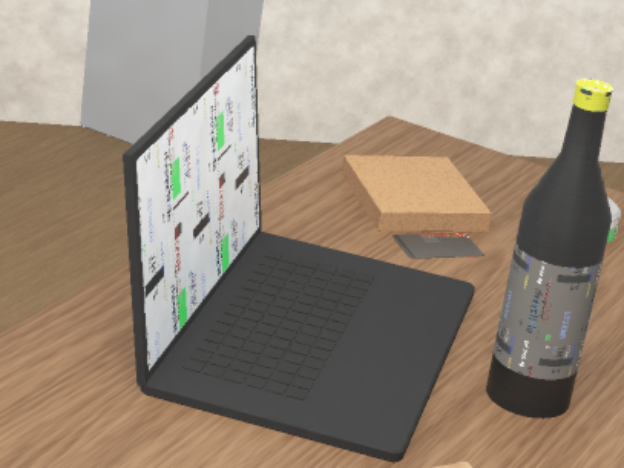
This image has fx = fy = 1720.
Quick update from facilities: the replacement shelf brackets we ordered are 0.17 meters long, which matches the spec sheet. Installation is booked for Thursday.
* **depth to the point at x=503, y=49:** 4.26 meters
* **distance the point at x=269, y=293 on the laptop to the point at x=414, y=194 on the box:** 0.3 meters
